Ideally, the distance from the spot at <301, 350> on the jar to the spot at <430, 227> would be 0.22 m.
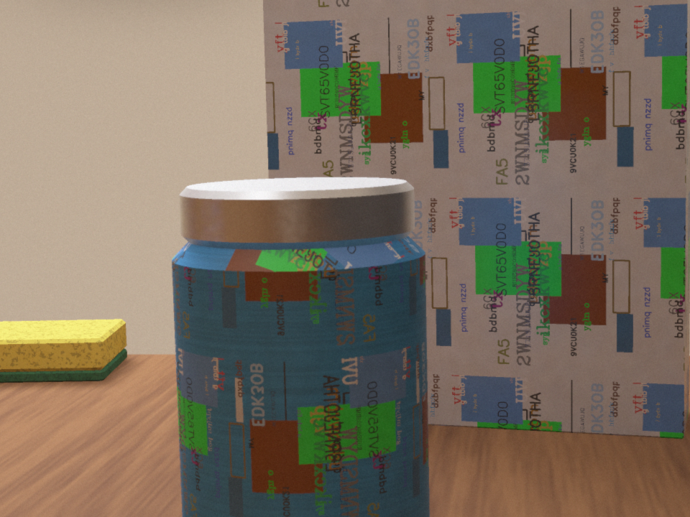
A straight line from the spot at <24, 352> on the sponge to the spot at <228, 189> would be 0.4 m long.
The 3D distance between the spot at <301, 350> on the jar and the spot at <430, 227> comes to 0.26 m.
